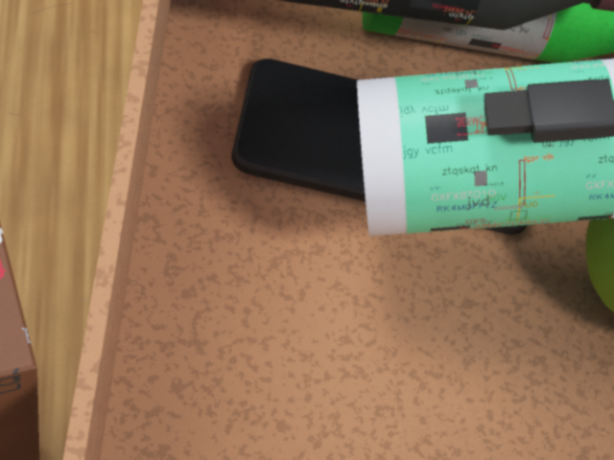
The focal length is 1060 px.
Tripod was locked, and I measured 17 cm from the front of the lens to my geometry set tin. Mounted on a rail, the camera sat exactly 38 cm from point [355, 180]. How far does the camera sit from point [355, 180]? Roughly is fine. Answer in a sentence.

The answer is 38 cm.

